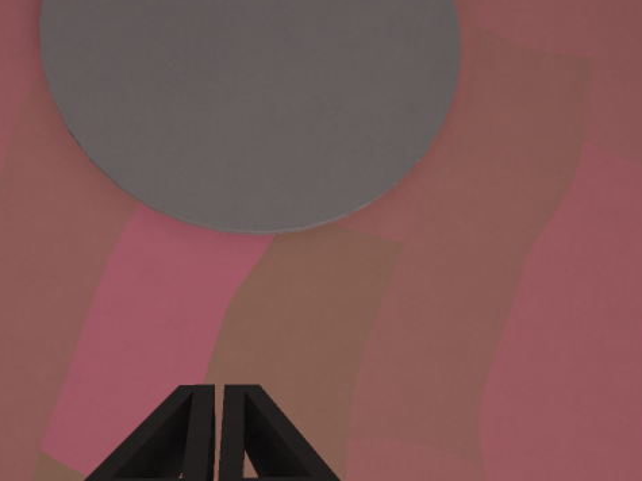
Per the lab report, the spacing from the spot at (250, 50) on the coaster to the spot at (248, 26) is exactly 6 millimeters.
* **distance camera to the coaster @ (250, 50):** 179 millimeters
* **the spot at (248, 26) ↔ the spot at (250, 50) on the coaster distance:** 6 millimeters
